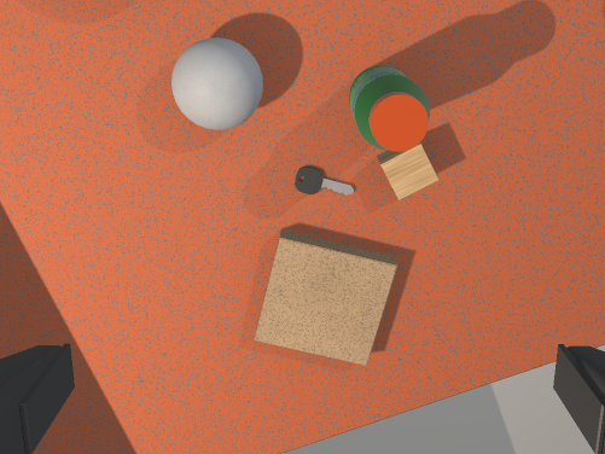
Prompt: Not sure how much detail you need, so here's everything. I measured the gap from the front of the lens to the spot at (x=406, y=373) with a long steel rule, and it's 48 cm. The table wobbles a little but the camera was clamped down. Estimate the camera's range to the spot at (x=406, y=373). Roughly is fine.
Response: 48 cm

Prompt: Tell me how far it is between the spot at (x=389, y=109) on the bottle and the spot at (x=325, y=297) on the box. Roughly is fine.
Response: 16 cm

